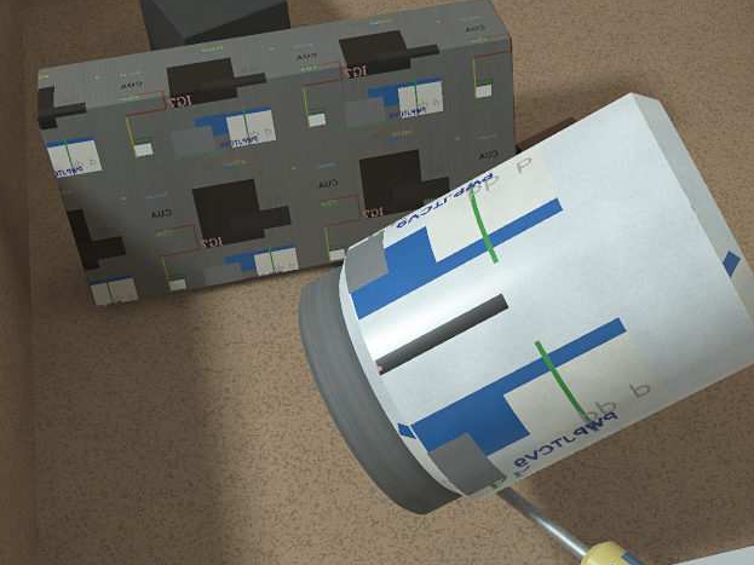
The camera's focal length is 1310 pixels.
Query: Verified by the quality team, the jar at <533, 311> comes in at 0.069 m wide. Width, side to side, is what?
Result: 0.069 m
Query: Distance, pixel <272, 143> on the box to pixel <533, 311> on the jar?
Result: about 0.16 m
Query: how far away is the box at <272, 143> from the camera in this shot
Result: about 0.42 m
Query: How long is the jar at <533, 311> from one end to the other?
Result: about 0.099 m
